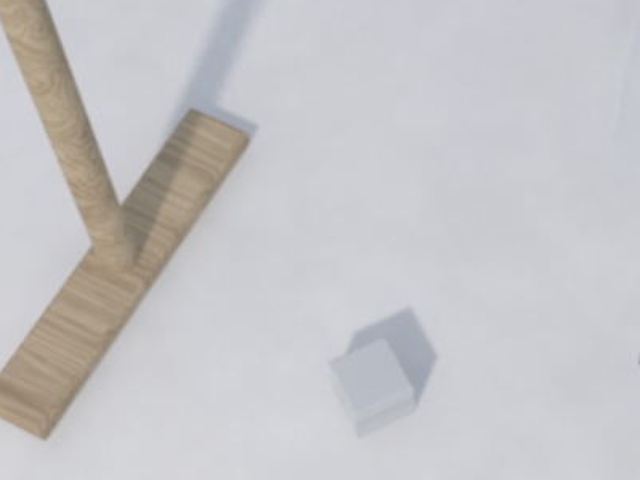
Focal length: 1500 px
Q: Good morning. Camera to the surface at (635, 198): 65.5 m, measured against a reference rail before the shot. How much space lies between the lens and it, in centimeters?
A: Roughly 65.5 cm. The 65.5 m figure must have the wrong number or unit.
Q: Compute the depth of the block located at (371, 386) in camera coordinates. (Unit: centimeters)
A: I'd estimate 59.3 cm.
